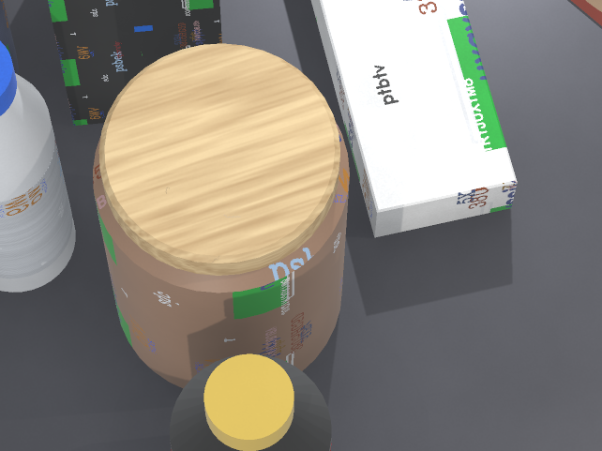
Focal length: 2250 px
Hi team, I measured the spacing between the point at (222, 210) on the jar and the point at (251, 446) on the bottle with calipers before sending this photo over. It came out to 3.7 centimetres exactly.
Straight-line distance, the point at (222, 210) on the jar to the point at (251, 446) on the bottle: 3.7 centimetres.
